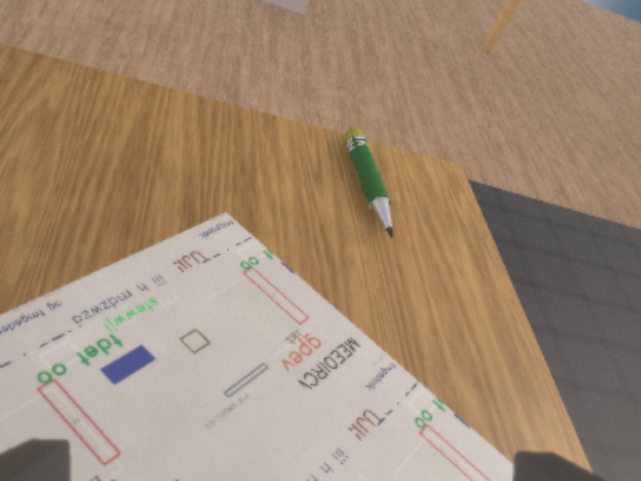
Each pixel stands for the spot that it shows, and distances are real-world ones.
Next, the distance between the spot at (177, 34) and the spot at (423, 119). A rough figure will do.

91 centimeters or so.

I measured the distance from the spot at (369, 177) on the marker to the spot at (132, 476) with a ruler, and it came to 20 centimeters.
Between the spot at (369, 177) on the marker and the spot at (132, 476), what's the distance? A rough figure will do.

20 centimeters

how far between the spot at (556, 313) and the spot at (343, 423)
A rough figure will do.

15 centimeters

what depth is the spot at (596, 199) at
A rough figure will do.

222 centimeters.

